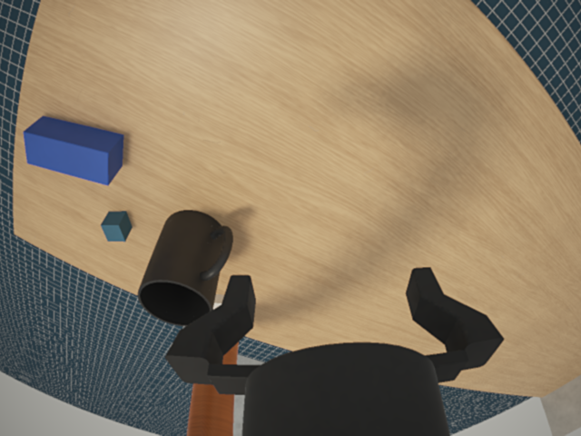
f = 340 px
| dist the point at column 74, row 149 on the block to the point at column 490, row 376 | 107cm. |
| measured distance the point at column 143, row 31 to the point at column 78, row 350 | 264cm. |
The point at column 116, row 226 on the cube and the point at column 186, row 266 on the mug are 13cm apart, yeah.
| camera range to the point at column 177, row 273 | 34cm. |
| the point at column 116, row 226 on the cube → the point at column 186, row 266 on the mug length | 13cm. |
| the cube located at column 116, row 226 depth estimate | 40cm. |
